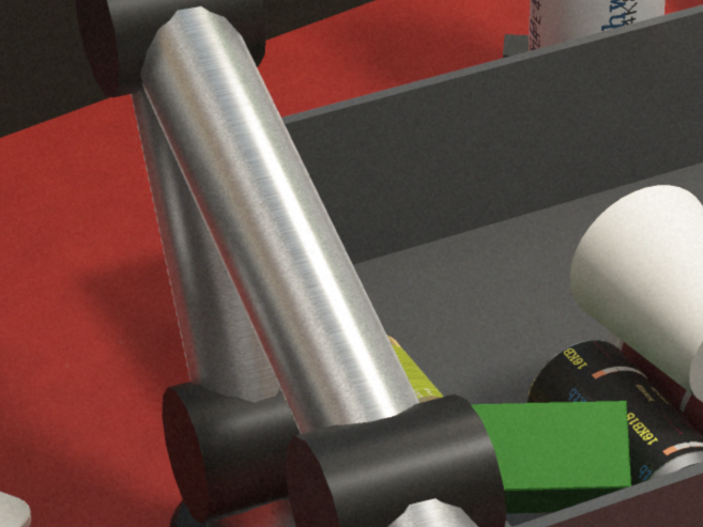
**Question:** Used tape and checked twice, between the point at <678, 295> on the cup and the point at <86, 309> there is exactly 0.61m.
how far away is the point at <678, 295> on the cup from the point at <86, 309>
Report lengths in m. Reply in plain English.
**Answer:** As the crow flies, the point at <678, 295> on the cup to the point at <86, 309> is 0.61m.

